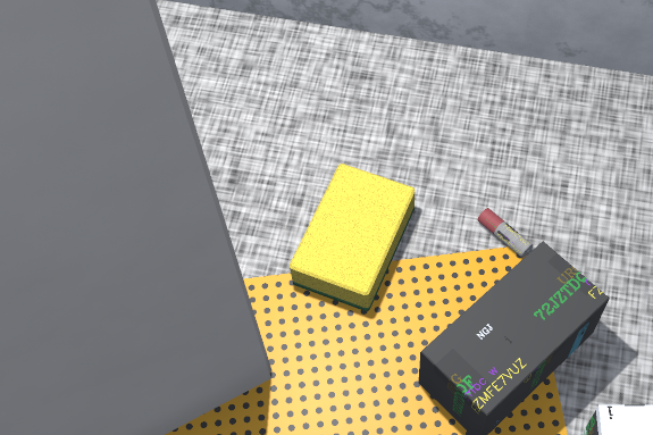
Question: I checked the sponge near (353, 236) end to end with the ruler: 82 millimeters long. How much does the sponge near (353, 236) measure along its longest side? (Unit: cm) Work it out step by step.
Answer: Physical size ≈ 8.2 cm (given)
Answer: 8.2 cm
